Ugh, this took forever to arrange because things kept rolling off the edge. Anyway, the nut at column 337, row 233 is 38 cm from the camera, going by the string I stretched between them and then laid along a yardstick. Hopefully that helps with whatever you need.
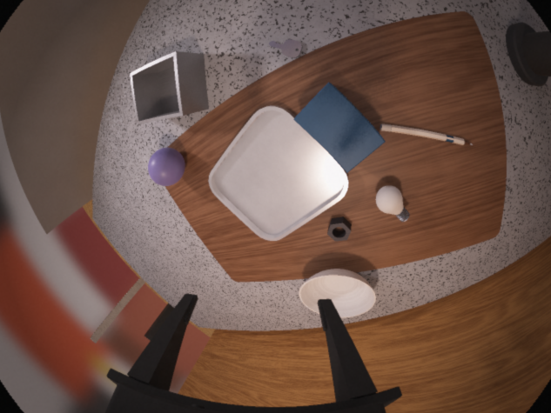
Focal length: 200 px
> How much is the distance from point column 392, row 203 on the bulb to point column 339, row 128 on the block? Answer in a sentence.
I get 14 cm.
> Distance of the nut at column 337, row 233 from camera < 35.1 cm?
no
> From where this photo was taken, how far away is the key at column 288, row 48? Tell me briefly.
Depth: 23.8 cm.
